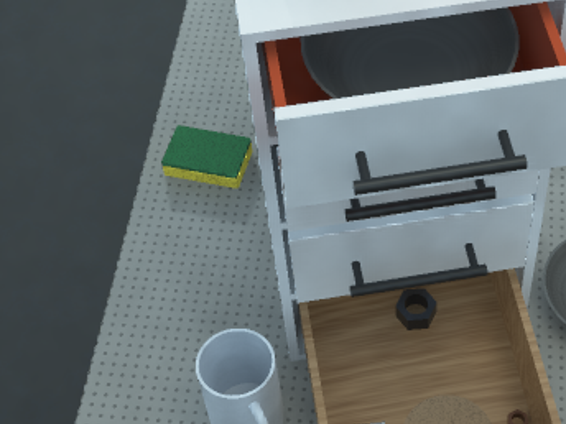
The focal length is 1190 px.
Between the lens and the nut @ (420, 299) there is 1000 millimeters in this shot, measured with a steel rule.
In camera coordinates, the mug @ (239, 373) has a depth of 971 millimeters.
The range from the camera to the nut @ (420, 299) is 1000 millimeters.
